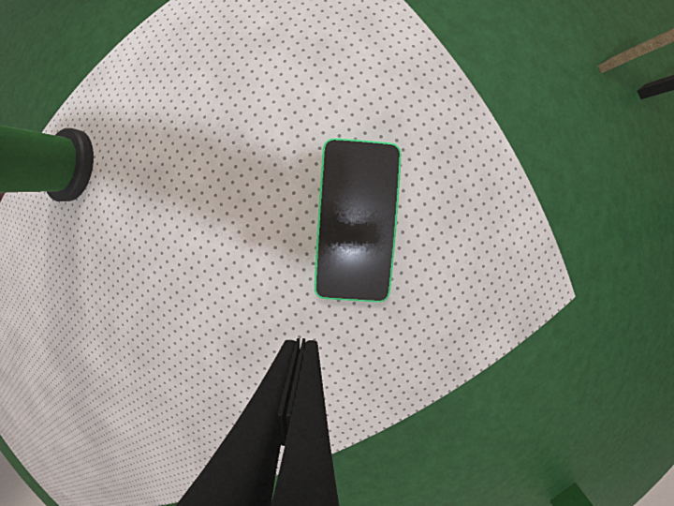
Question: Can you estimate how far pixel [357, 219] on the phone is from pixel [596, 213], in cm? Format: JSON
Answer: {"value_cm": 140.3}

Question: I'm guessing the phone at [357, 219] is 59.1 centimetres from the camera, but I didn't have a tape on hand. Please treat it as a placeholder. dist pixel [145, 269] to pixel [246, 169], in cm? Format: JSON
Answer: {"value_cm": 15.6}

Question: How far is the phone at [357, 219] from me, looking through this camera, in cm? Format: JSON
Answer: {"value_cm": 27.4}

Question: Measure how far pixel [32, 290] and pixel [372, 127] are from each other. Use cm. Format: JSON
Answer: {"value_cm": 51.2}

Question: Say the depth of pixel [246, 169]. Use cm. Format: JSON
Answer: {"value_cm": 27.6}

